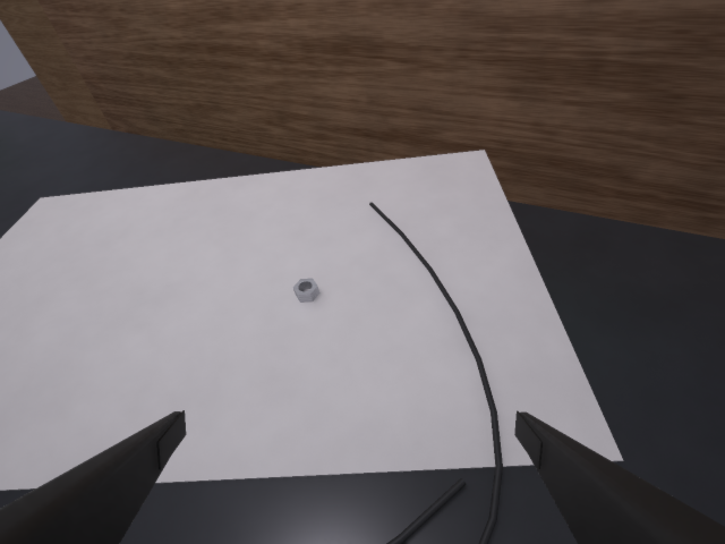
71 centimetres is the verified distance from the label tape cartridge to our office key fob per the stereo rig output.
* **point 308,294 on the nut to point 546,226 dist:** 23.7 centimetres.
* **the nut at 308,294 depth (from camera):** 34.9 centimetres.
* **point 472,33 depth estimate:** 62.4 centimetres.
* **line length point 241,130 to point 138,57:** 31.1 centimetres.
